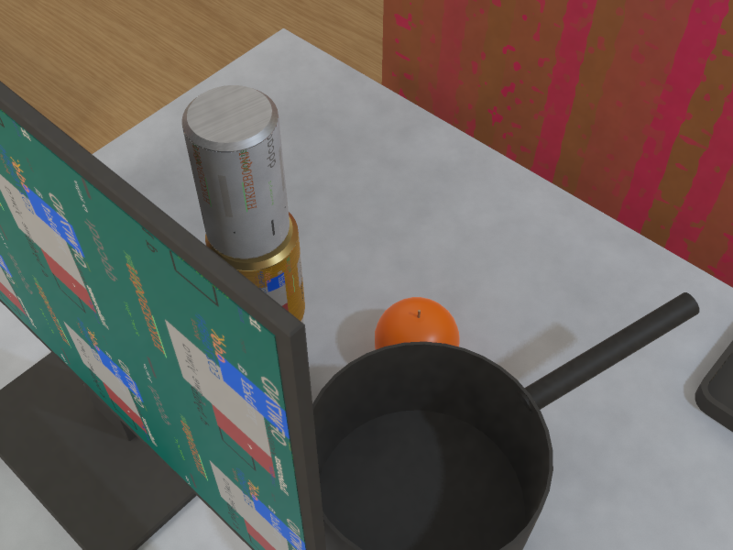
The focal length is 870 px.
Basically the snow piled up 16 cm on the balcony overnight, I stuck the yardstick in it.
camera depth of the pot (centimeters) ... 82
